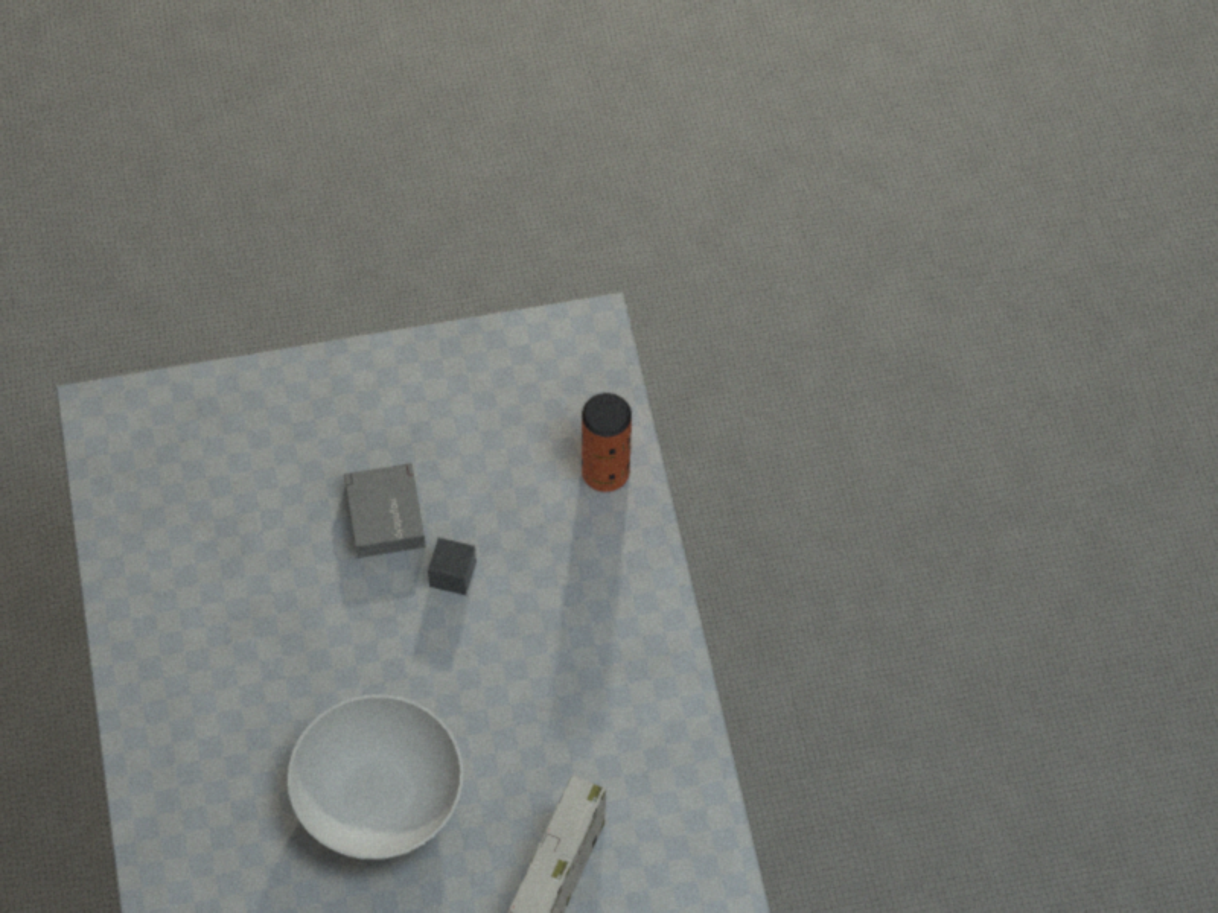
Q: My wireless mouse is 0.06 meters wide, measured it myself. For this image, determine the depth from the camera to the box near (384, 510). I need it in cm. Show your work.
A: True size: about 7.3 cm
Opposite edges: (350, 516), (418, 505)
Size in pixels = sqrt((418 - 350)^2 + (516 - 505)^2) = 69 px
Focal length: about 2810 px
Distance from the camera = focal length * true size / size in pixels = 2810 * 7.3 / 69 = 297.3 cm
